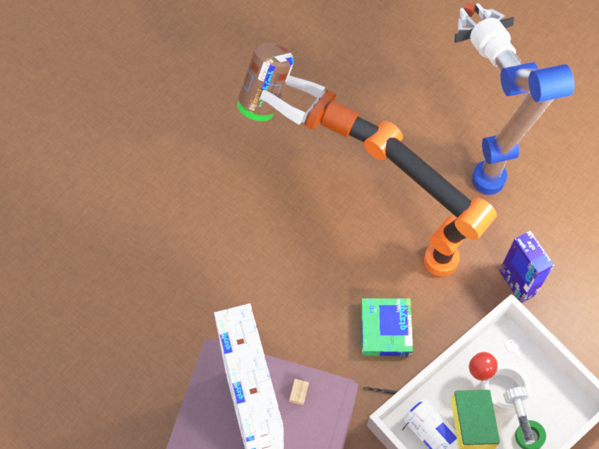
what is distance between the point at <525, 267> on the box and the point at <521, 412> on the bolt approximately 0.29 metres
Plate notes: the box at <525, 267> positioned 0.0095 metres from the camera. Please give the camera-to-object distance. 0.0095 metres can't be right. It looks like about 2.09 metres.
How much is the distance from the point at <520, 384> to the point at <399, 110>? approximately 0.7 metres
